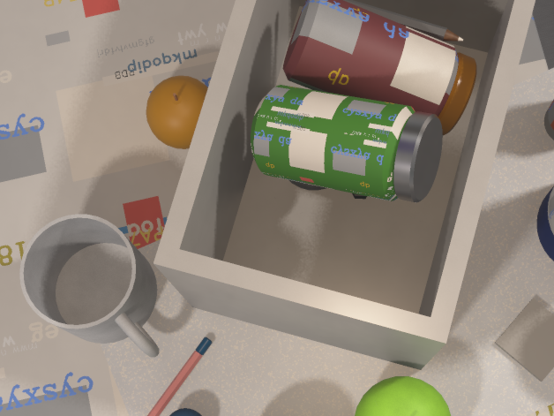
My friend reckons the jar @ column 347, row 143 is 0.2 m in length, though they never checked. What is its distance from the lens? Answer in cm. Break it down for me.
True size ≈ 13.1 cm
Edges: (252, 124), (439, 161)
Size in the image = √((439 - 252)² + (161 - 124)²) = 191 px
Focal length ≈ 900 px
Distance = focal length · true size / size in the image = 900 · 13.1 / 191 = 61.7 cm
